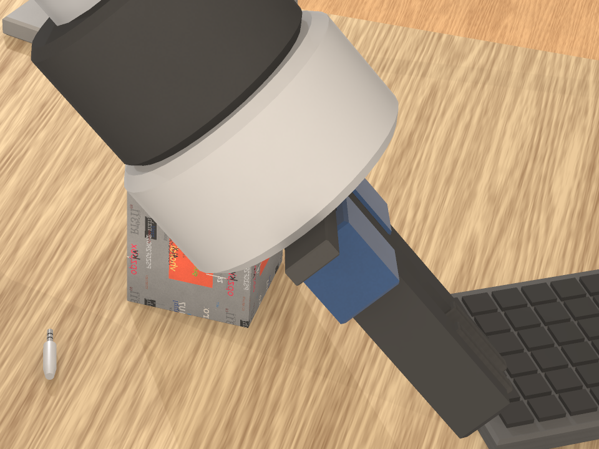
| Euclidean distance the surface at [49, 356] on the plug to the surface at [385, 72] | 39 cm |
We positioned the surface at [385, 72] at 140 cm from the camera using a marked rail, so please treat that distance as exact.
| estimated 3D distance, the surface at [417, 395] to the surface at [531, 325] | 8 cm |
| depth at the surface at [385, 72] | 140 cm |
